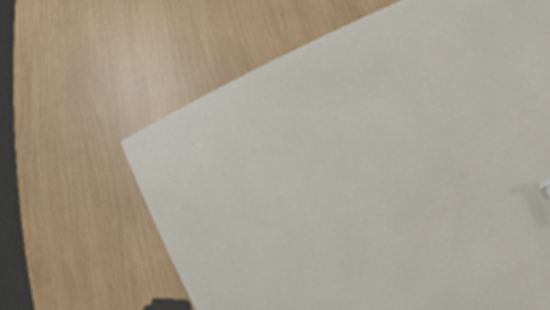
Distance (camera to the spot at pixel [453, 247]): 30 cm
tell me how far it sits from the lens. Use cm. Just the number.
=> 30
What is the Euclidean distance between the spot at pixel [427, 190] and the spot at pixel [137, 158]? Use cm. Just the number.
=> 19.6
